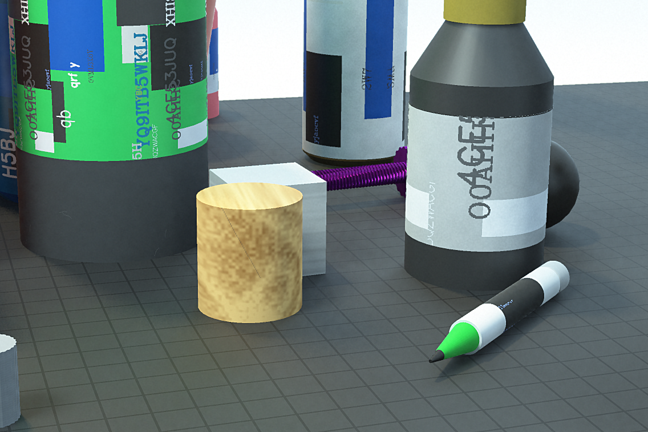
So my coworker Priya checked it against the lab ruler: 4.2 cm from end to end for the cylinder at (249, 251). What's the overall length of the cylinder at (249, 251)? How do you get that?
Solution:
Actual span: about 4.2 cm, as given
Answer: 4.2 cm
